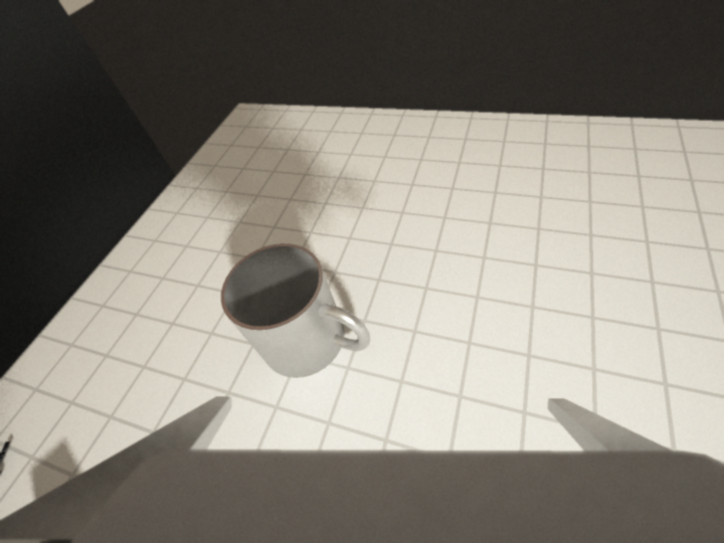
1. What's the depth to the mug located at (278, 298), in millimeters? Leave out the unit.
369
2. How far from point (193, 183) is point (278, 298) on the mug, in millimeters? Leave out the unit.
277
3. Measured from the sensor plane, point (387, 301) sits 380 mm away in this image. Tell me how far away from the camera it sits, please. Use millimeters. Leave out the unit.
380
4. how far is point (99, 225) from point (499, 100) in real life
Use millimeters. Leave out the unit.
1978
